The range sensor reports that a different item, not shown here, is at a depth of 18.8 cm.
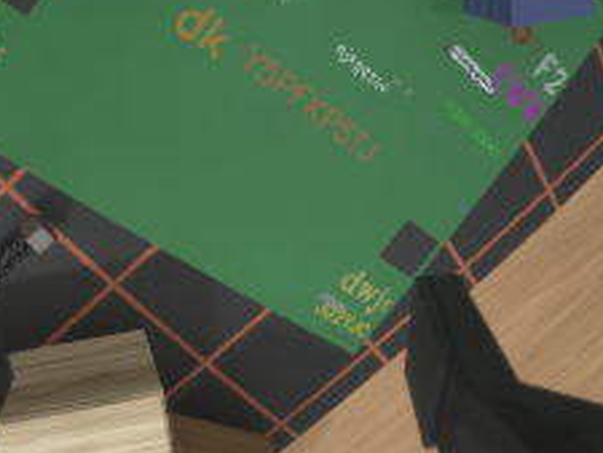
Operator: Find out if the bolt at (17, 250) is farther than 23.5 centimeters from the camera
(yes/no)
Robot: no
